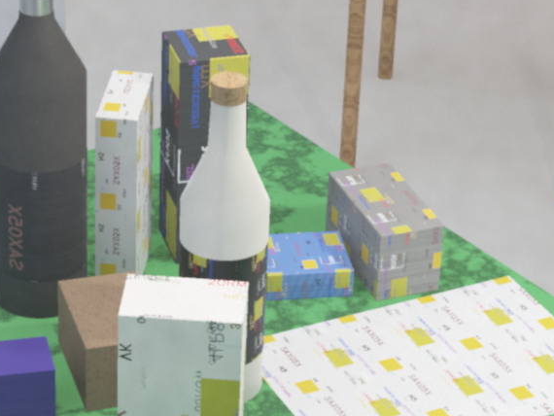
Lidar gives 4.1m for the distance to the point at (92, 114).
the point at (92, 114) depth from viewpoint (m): 4.1
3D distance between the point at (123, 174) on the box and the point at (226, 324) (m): 0.3
